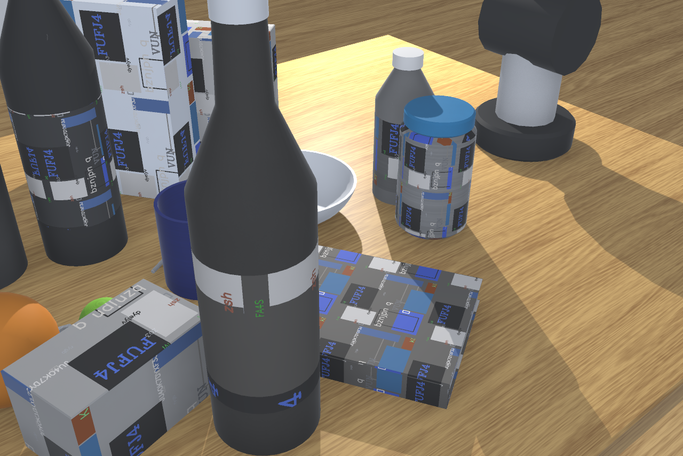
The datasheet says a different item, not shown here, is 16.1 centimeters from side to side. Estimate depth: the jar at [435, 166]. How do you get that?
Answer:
Actual size ≈ 6.8 cm
Edges: (398, 165), (472, 169)
Size in pixels = √((472 − 398)² + (169 − 165)²) = 74 px
Focal length ≈ 730 px
Distance from the camera = focal length × actual size ÷ size in pixels = 730 × 6.8 ÷ 74 = 67.1 cm
